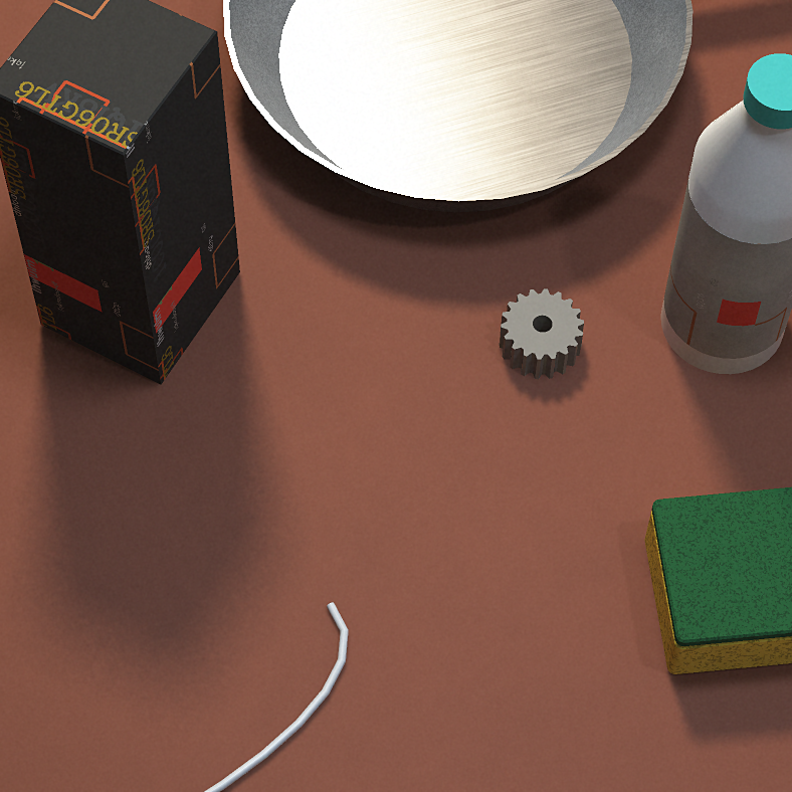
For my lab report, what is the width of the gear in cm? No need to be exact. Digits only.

4

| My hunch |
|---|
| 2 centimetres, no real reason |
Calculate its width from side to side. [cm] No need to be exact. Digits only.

4

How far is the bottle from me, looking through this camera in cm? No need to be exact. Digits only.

100

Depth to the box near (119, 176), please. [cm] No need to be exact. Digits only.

96

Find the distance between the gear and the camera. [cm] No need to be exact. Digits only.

110

